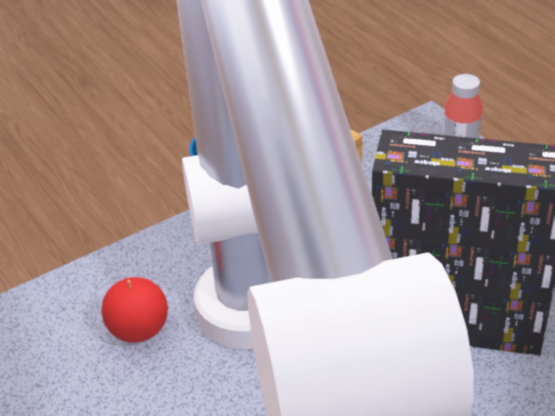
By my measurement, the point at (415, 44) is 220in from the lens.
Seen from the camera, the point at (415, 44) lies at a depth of 220in.
